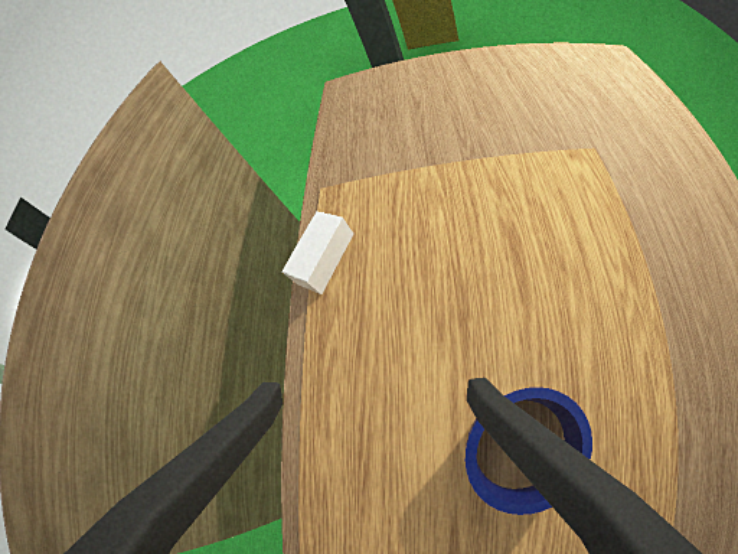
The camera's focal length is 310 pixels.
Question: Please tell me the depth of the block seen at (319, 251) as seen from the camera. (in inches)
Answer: 12

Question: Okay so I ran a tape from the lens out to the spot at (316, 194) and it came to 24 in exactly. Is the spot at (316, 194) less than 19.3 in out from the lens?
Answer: No

